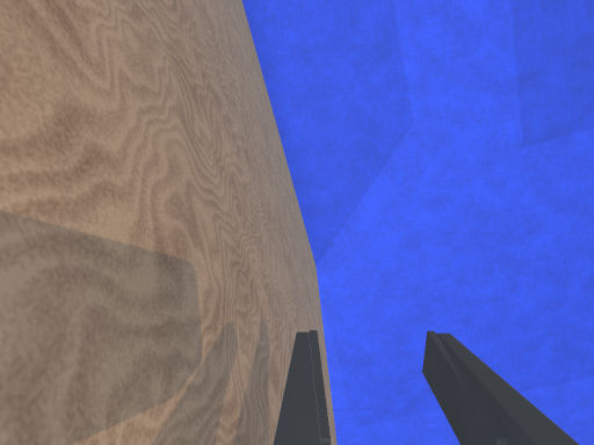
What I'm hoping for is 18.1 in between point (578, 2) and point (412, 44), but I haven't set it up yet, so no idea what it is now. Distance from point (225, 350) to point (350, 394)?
Roughly 45 in.

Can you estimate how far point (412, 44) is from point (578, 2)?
Roughly 15.3 in.

